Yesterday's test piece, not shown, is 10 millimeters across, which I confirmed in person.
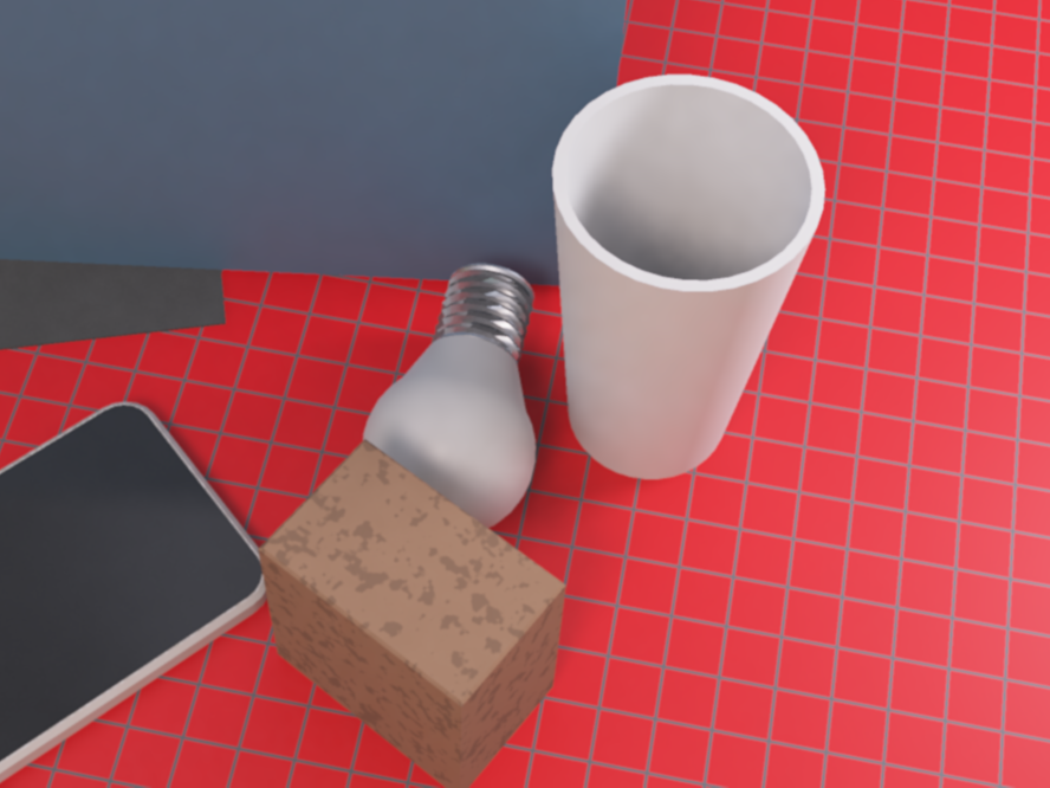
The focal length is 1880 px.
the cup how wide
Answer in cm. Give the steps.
Distance: about 46.3 cm
Endpoints: (556, 224), (773, 321)
Span in the image = sqrt((773 - 556)^2 + (321 - 224)^2) = 238 px
Actual span = distance * span in the image / focal length = 46.3 * 238 / 1880 = 5.9 cm
